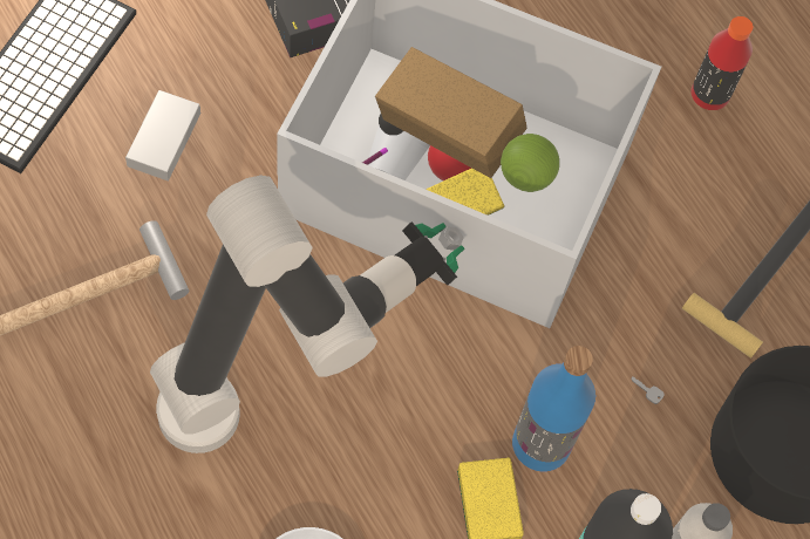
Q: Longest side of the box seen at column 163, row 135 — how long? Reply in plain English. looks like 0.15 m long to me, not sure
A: 0.12 m.
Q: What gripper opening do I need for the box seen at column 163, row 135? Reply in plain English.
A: Around 0.07 m, I'd say.
